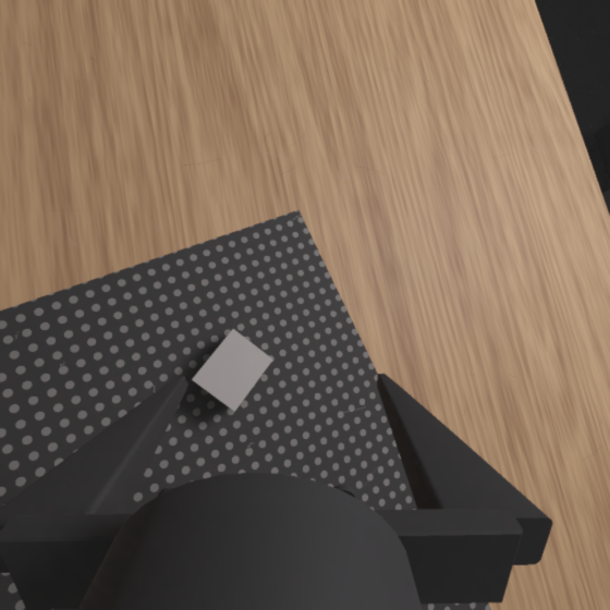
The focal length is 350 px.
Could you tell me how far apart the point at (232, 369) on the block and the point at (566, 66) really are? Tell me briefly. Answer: It comes to 241.3 cm.
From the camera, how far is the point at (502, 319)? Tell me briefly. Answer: It's about 34.1 cm away.
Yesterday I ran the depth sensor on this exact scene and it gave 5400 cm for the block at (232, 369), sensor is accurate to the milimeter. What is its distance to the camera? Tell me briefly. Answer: That 5400 cm doesn't fit this picture. I'd estimate 23.4 cm.
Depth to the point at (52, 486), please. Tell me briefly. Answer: 8.8 cm.
